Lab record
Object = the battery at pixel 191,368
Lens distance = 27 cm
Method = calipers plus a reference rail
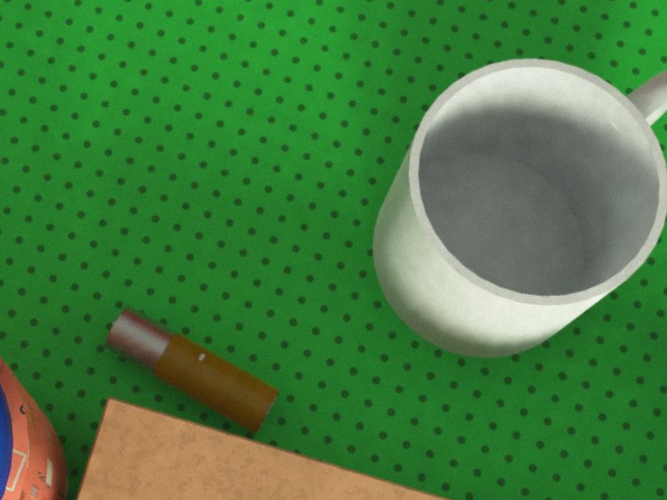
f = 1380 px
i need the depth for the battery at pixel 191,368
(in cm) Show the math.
Depth = 27.0 cm (from the question)
Answer: 27.0 cm
